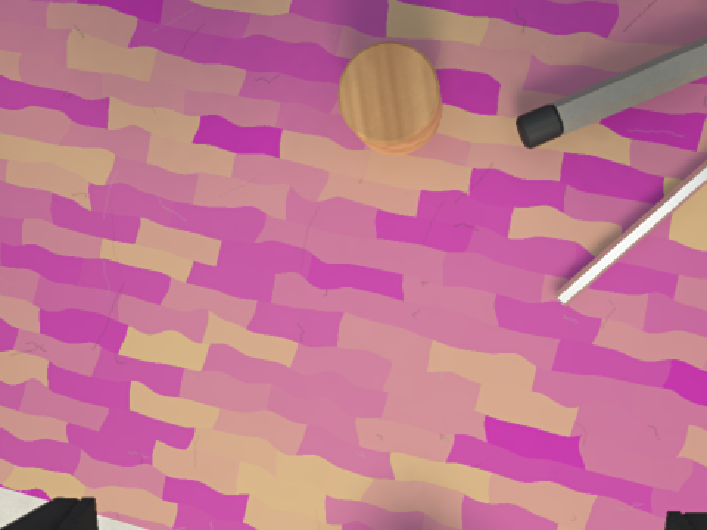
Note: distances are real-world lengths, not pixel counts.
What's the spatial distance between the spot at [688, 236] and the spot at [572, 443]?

approximately 6.8 centimeters

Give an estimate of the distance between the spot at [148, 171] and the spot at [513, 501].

approximately 15.2 centimeters

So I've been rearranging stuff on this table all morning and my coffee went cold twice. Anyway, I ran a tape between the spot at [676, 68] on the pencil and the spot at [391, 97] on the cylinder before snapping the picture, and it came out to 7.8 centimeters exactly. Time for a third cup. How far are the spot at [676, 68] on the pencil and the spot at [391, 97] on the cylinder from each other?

7.8 centimeters

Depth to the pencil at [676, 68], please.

approximately 17.6 centimeters

